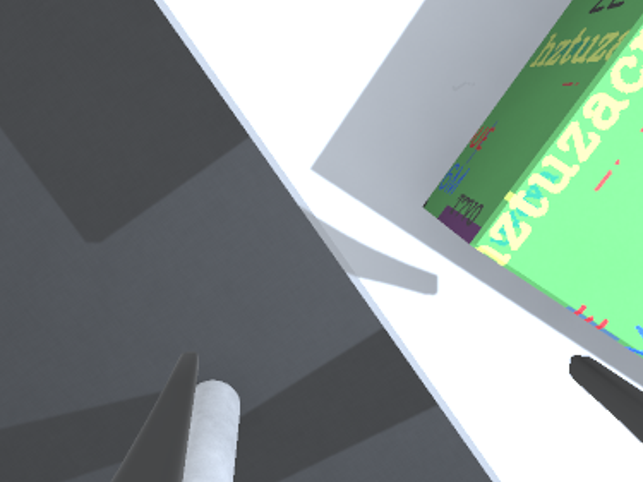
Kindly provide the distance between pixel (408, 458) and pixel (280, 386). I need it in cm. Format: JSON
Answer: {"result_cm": 24.8}
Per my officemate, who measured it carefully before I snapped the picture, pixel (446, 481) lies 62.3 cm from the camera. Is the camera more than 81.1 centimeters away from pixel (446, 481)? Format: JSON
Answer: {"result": false}
